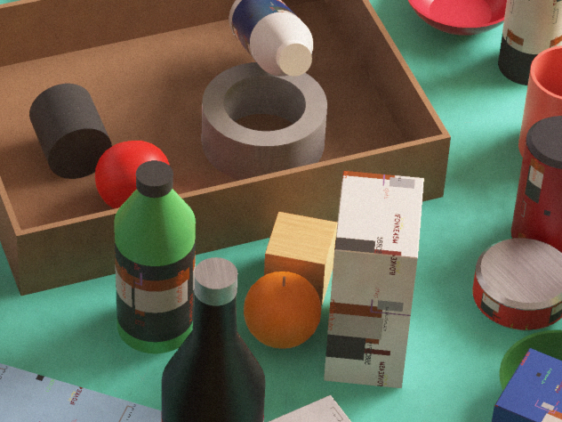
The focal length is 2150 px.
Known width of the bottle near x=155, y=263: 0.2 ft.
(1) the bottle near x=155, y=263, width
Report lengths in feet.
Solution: 0.2
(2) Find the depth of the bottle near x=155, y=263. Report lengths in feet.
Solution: 5.4
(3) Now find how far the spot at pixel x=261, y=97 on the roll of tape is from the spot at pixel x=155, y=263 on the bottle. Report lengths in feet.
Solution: 1
